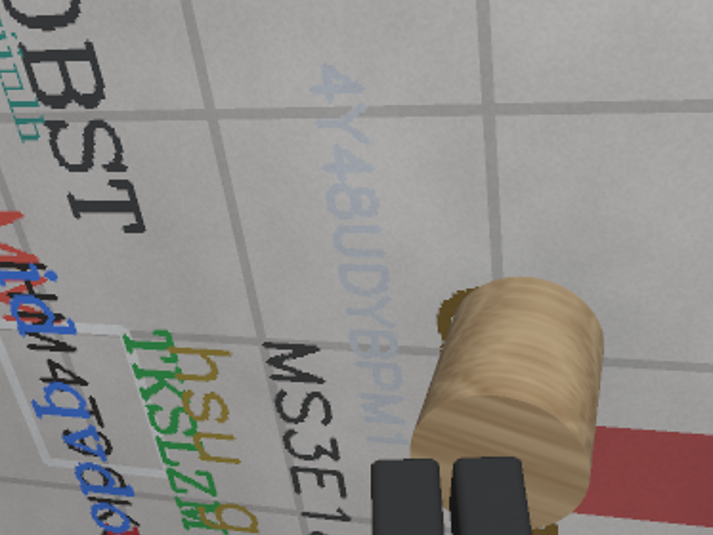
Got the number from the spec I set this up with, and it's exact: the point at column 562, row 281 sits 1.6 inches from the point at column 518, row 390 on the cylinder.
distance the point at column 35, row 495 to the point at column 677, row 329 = 8.3 inches
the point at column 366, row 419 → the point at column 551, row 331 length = 2.8 inches
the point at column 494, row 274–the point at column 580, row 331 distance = 1 inch
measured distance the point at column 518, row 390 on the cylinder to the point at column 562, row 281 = 1.6 inches
